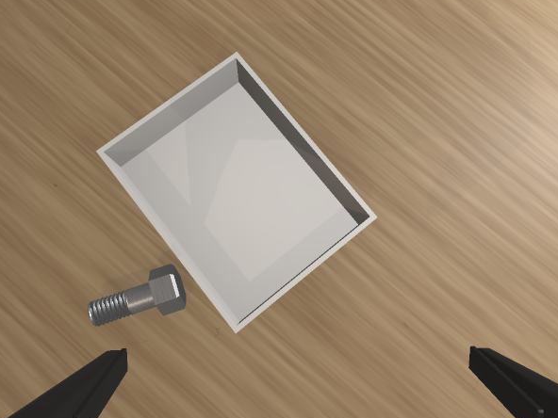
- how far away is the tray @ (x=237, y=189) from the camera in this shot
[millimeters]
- 210mm.
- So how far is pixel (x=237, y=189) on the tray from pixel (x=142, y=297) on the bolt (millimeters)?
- 67mm.
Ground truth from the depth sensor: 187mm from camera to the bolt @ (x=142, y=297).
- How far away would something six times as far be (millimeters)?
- 1122mm.
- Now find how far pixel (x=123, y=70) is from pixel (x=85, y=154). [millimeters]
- 49mm.
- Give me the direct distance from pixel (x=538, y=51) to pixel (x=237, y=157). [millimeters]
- 175mm.
